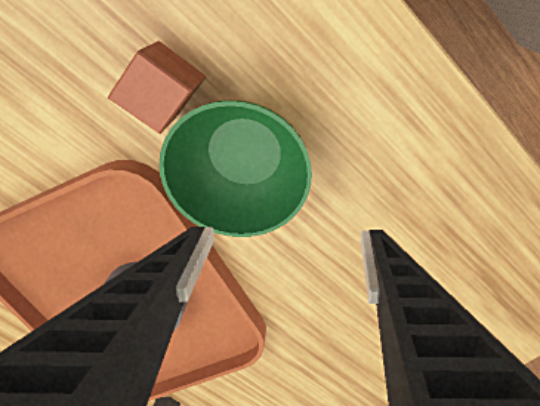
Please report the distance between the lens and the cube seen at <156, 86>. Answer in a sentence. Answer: The depth is 26.1 centimeters.
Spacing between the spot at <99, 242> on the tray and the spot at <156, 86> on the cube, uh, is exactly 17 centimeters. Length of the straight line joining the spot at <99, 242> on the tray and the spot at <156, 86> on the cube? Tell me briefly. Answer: 17 centimeters, as you mentioned.
